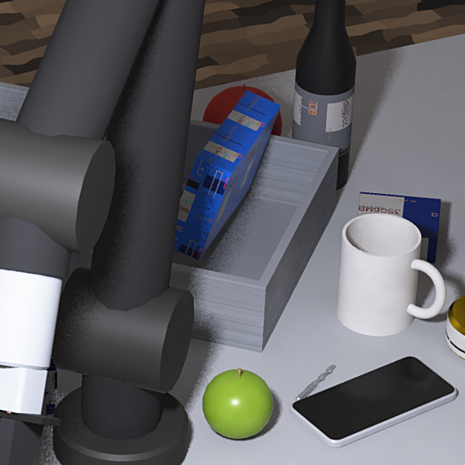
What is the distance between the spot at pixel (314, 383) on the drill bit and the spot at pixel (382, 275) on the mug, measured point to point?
Approx. 0.13 m.
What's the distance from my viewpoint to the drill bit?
Approx. 3.08 m.
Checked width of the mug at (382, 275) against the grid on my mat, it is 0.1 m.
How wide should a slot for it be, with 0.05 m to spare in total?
0.15 m.
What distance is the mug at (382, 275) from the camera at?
Approx. 3.17 m.
